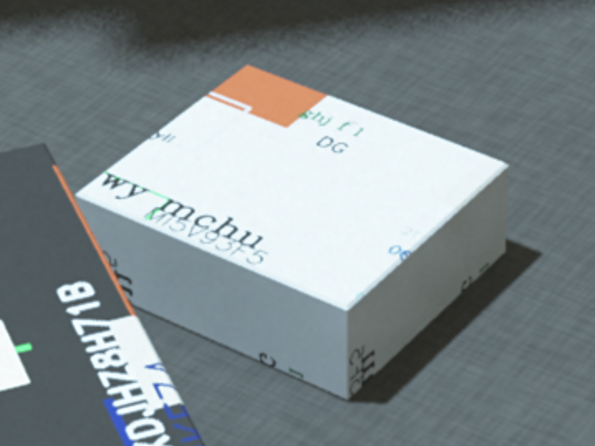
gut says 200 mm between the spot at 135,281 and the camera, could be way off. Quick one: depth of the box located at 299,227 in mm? 645
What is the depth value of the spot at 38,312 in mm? 565
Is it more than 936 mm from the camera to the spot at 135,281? nope
